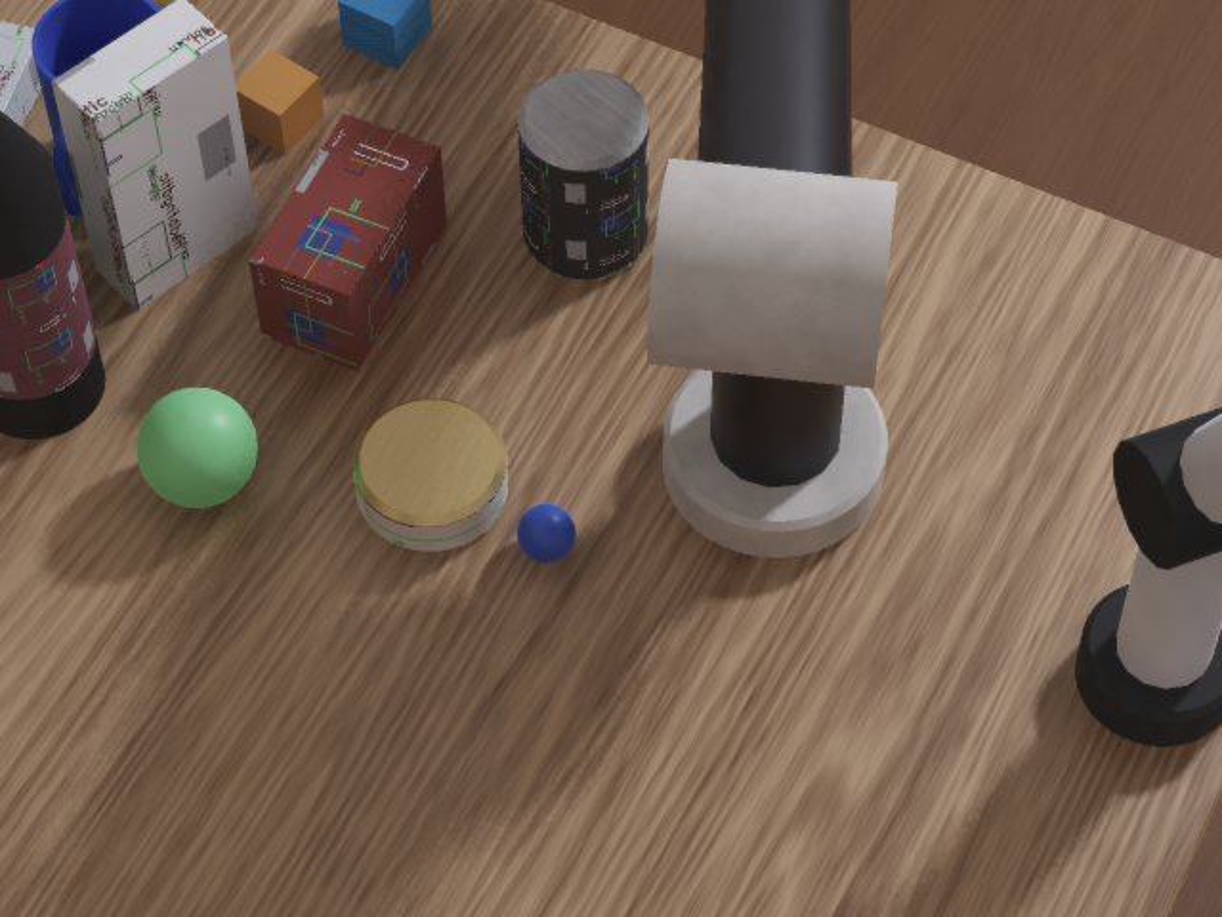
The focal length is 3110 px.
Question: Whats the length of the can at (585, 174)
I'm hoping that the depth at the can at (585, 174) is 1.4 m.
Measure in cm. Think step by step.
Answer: Depth ≈ 179.3 cm
Endpoints: (583, 69), (583, 279)
Size in pixels = 279 - 69 = 210 px
Real size = depth × size in pixels / focal length = 179.3 × 210 / 3110 = 12.1 cm
